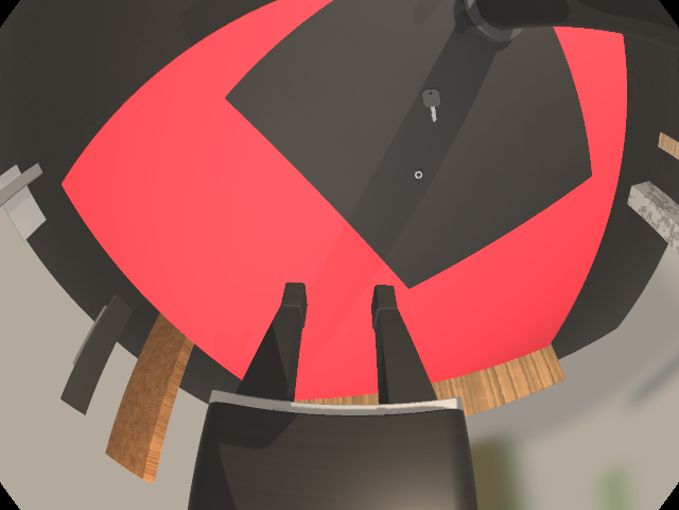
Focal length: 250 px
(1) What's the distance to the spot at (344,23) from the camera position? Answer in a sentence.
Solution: In camera coordinates, the spot at (344,23) has a depth of 205 millimeters.
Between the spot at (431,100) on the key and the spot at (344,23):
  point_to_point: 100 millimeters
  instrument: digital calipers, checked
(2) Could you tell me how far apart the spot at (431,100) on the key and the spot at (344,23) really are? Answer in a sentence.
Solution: The straight-line distance between the spot at (431,100) on the key and the spot at (344,23) is 100 millimeters.
